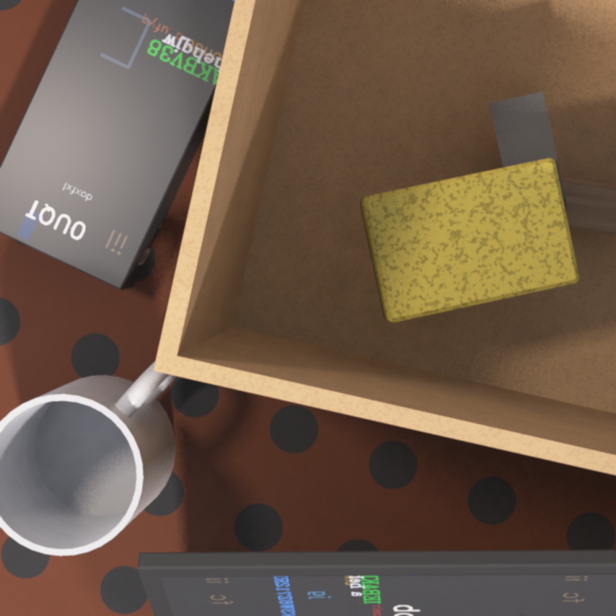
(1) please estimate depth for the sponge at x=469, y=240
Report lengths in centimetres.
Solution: Roughly 100.3cm
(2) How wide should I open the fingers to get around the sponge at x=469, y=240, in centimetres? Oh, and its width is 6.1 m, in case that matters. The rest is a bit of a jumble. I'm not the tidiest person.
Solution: About 6.1cm, going by the photo. Is 6.1 m a typo?
